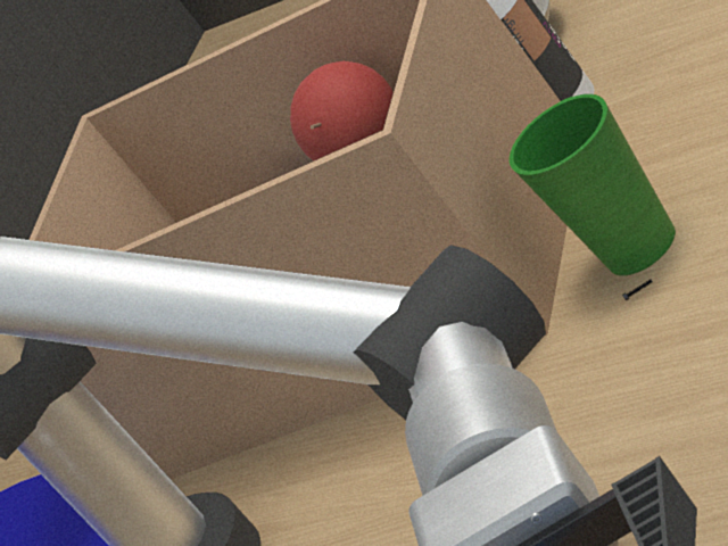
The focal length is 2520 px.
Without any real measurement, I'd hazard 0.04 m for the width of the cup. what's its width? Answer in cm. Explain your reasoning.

Depth ≈ 148.0 cm
Edges: (562, 221), (633, 154)
Span in the image = √((633 - 562)² + (221 - 154)²) = 98 px
Actual span = depth × span in the image / focal length = 148.0 × 98 / 2520 = 5.8 cm
